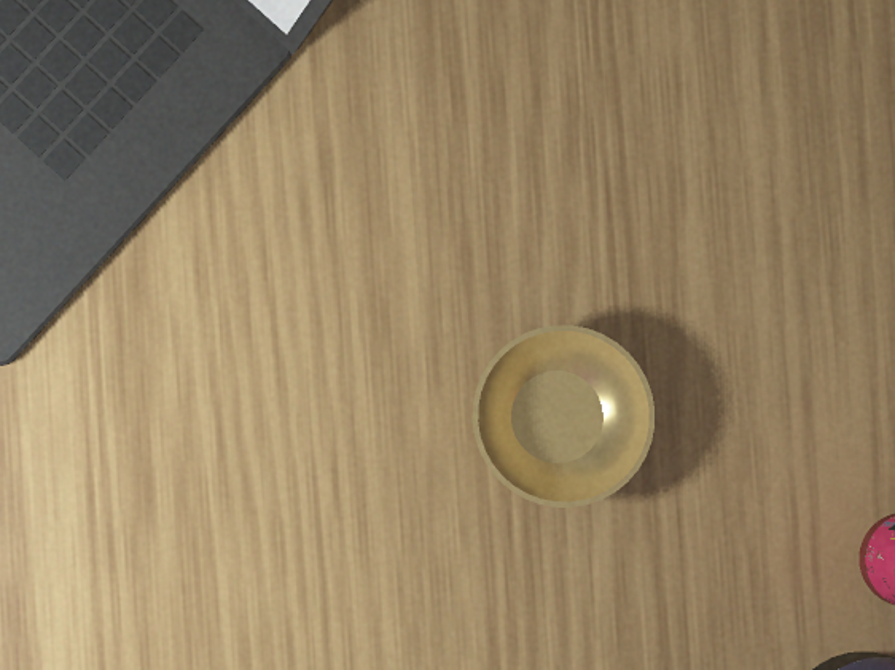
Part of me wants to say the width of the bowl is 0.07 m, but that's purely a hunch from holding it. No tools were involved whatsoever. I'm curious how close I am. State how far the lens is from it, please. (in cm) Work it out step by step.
Real size ≈ 9.5 cm
Edges: (473, 416), (653, 416)
Apparent size = 653 - 473 = 180 px
Focal length ≈ 2520 px
Distance = focal length * real size / apparent size = 2520 * 9.5 / 180 = 133.0 cm
